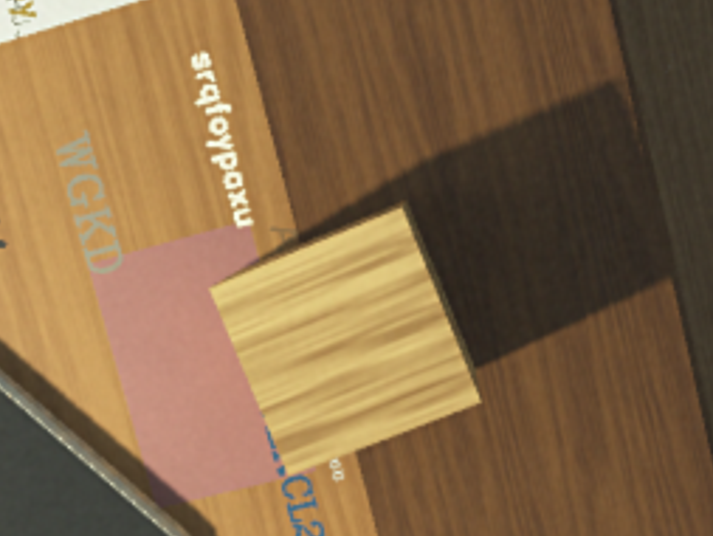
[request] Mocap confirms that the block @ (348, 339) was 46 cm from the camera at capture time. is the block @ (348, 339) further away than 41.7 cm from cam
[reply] Yes.
